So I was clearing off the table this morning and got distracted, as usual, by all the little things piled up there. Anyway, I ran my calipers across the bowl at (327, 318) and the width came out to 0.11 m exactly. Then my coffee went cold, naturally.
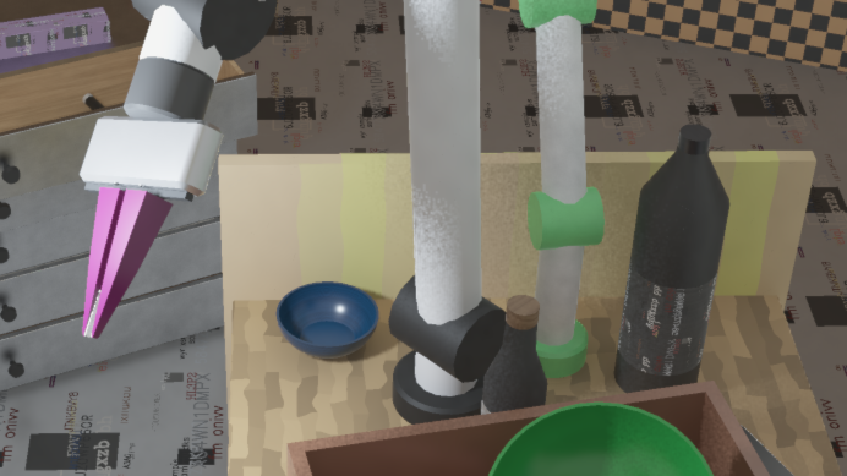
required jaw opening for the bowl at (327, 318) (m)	0.11
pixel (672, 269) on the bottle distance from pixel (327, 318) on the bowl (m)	0.41
